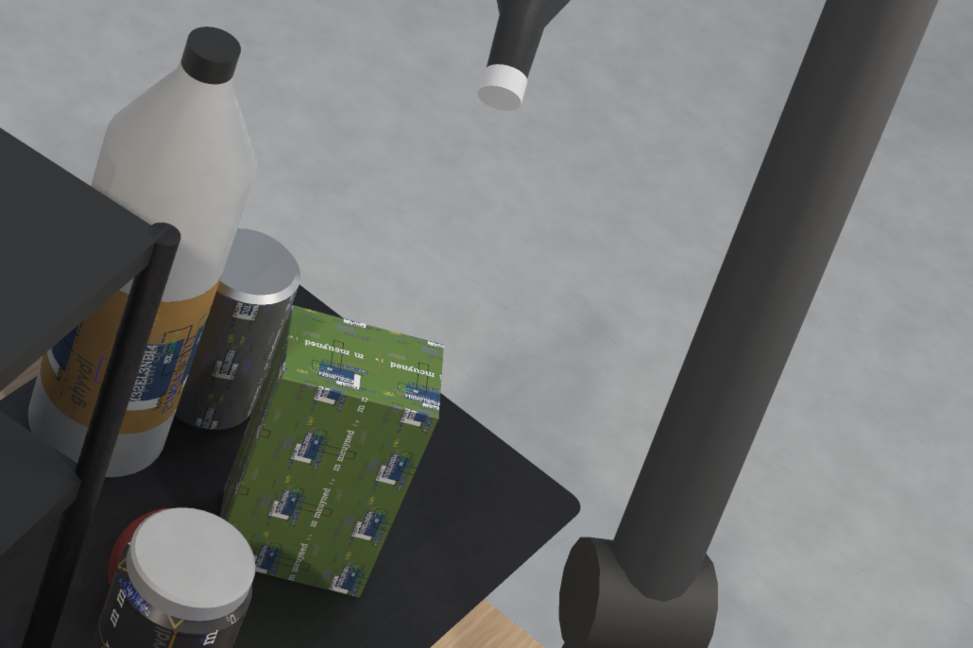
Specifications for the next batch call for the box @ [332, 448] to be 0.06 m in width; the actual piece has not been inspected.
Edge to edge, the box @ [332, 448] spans 0.1 m.
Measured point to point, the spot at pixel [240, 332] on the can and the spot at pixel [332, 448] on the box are 0.12 m apart.
